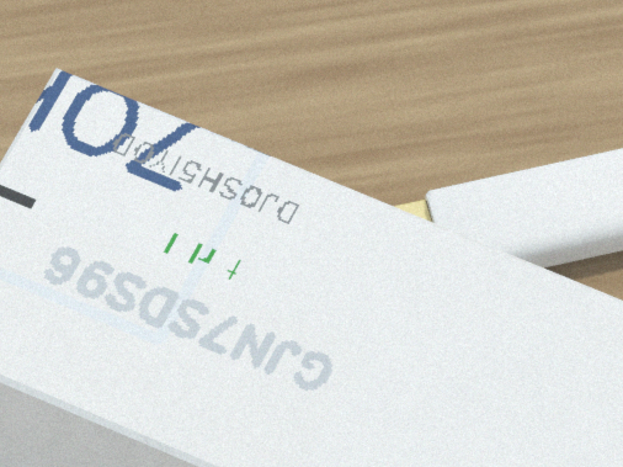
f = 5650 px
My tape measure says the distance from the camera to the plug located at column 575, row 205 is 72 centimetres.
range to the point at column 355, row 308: 69 centimetres.
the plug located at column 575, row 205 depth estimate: 72 centimetres.
